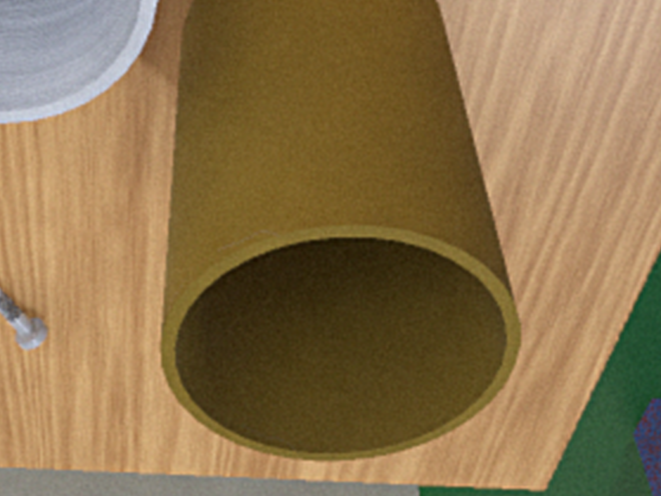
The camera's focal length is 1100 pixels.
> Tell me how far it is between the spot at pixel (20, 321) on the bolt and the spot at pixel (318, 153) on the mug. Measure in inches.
approximately 7.4 in
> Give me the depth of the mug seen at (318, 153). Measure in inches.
approximately 8.8 in
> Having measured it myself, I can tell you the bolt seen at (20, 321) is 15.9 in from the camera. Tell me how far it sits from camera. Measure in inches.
15.9 in
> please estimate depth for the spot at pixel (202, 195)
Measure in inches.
approximately 9.8 in
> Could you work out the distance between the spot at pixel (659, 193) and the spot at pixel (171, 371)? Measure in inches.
approximately 8.3 in
